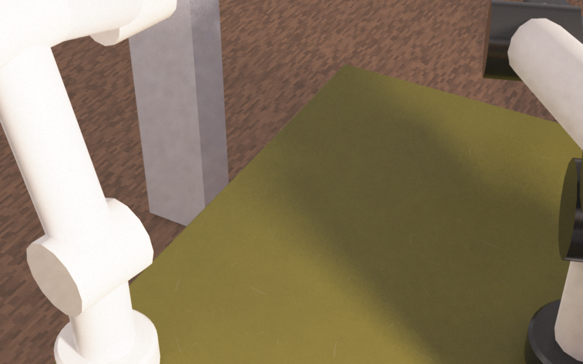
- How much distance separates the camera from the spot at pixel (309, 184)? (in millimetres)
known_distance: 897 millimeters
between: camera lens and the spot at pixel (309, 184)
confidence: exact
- 897 millimeters
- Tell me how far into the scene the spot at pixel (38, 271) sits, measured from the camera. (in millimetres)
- 648 millimeters
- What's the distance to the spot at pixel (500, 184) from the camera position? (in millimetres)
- 896 millimeters
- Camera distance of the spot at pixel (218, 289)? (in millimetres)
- 787 millimeters
